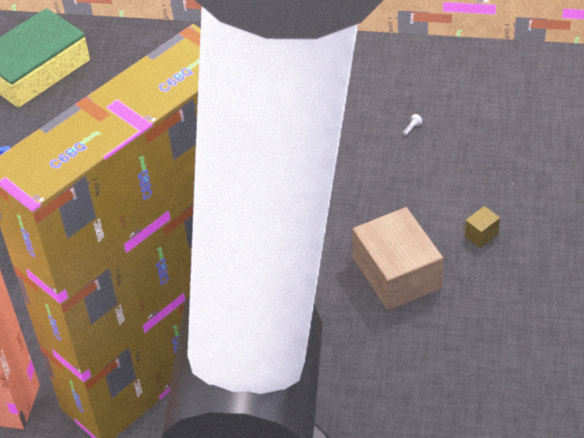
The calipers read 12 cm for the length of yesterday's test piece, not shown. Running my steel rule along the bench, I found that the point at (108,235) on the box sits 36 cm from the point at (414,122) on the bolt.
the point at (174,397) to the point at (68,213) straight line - 11.4 cm
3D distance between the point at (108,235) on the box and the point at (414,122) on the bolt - 36 cm
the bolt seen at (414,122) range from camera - 104 cm
